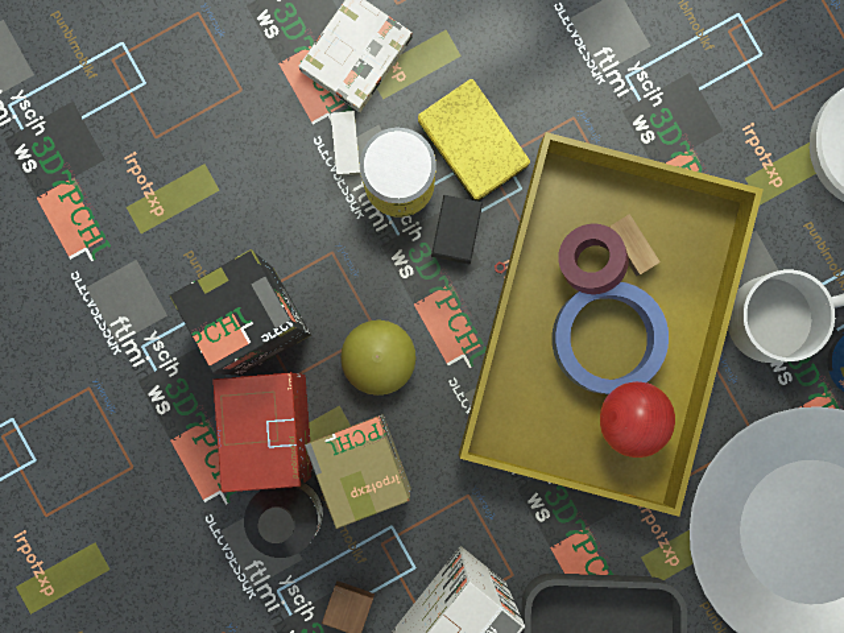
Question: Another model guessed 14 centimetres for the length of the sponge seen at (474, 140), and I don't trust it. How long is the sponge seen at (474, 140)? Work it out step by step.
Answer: Depth: about 152.9 cm
Opposite edges: (444, 98), (503, 183)
Span in pixels = sqrt((503 - 444)^2 + (183 - 98)^2) = 103 px
Focal length: about 1660 px
True span = depth * span in pixels / focal length = 152.9 * 103 / 1660 = 9.5 cm
